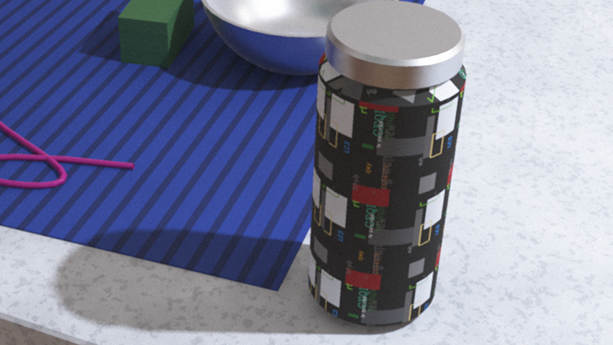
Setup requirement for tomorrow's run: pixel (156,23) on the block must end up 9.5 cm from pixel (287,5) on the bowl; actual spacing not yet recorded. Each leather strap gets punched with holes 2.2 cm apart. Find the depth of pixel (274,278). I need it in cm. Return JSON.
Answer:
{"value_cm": 53.2}
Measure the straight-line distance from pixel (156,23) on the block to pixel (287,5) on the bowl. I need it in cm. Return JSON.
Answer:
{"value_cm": 11.8}
